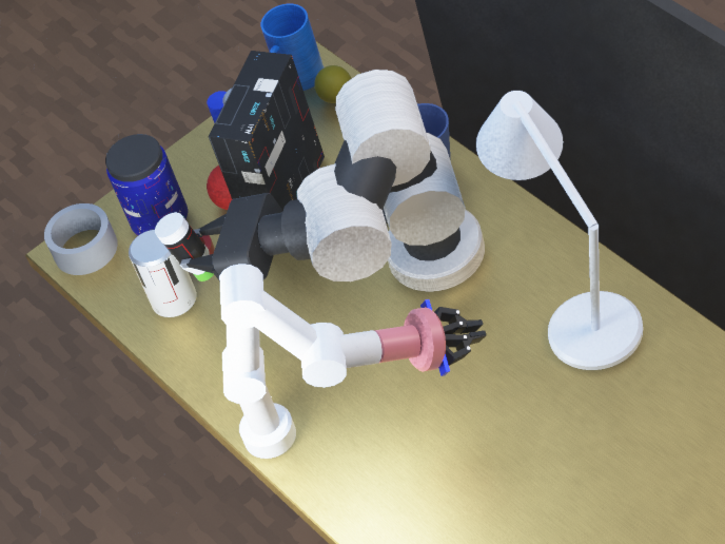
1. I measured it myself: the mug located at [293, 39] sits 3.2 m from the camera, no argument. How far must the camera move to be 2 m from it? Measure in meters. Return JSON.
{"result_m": 1.2}
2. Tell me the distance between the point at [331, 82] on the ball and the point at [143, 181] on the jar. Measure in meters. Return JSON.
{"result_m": 0.3}
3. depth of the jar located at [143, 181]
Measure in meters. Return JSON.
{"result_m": 3}
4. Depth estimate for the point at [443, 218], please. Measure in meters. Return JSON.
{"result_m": 2.9}
